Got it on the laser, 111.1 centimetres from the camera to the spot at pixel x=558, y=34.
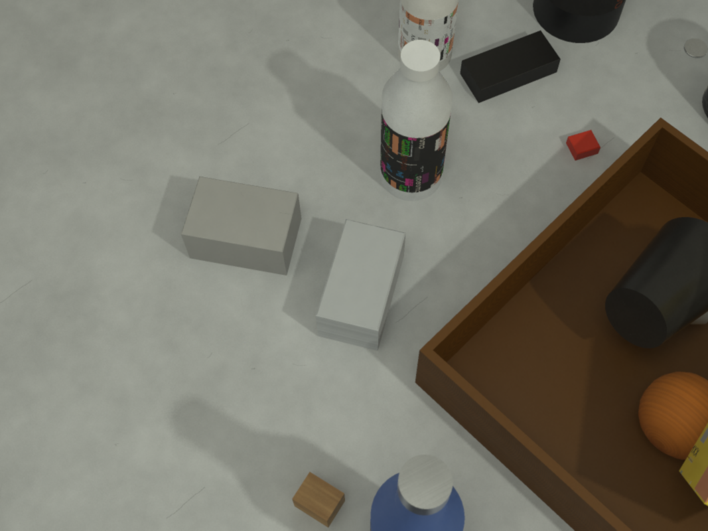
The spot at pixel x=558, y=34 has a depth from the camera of 111.1 centimetres.
